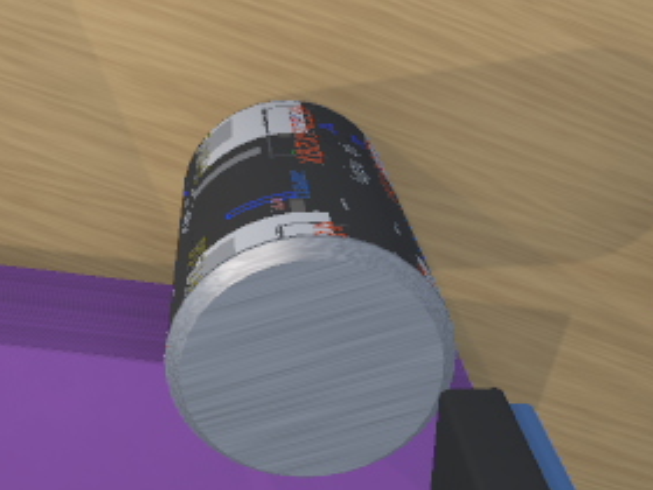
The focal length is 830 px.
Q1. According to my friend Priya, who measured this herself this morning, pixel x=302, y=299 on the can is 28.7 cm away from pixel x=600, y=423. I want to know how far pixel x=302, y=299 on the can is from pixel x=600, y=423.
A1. 28.7 cm

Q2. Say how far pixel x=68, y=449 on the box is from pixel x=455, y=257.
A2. 20.7 cm

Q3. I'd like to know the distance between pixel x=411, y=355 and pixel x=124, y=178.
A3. 17.8 cm

